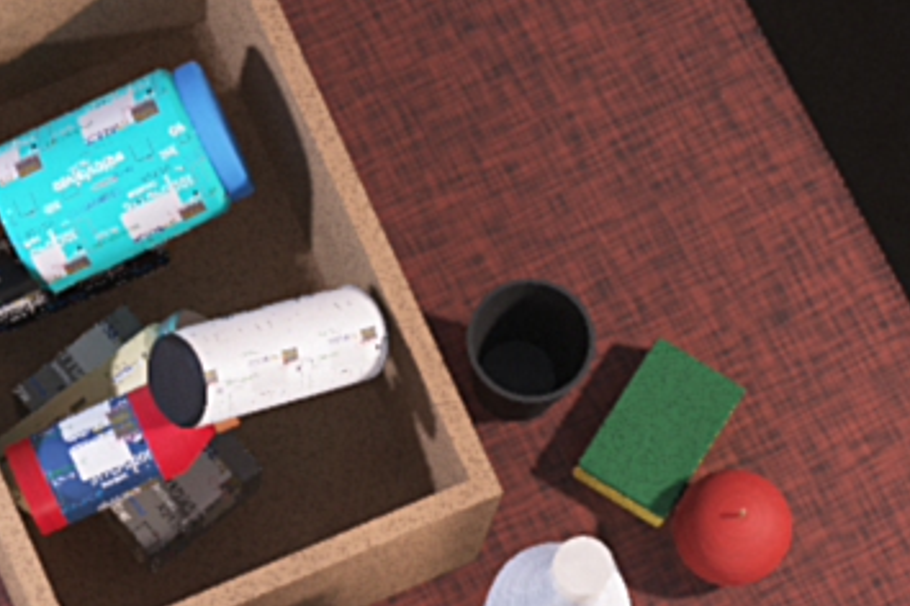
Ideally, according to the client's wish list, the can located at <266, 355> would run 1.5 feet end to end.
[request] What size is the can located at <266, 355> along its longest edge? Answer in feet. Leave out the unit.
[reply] 0.5
